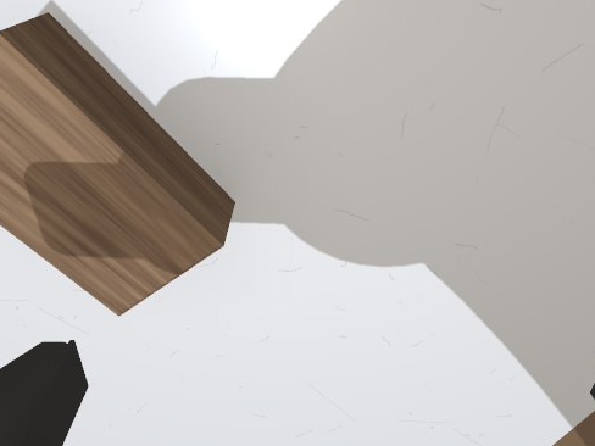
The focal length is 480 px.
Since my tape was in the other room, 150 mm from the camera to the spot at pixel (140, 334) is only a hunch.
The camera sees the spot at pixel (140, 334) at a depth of 172 mm.
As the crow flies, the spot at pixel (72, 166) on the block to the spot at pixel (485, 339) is 142 mm.
